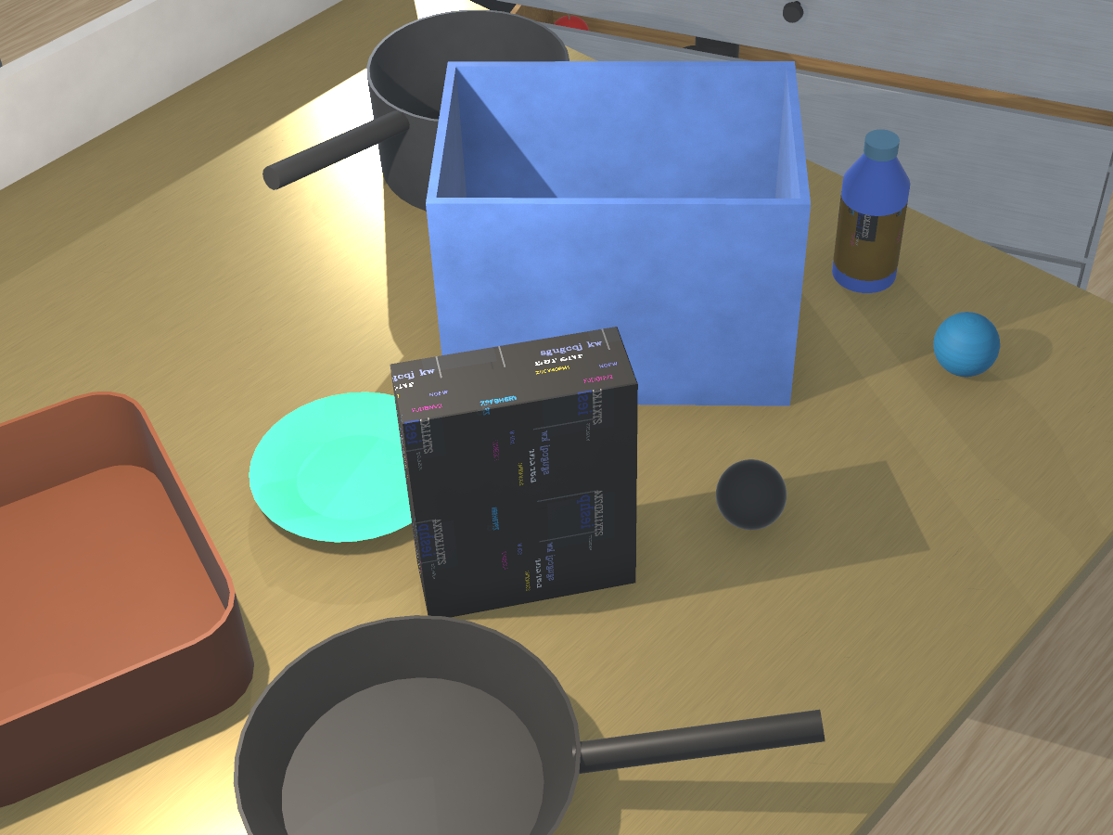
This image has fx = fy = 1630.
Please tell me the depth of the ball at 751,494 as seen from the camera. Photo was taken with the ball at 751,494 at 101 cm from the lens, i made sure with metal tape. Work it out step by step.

Distance from the camera ≈ 101.0 cm, as given
Answer: 101.0 cm
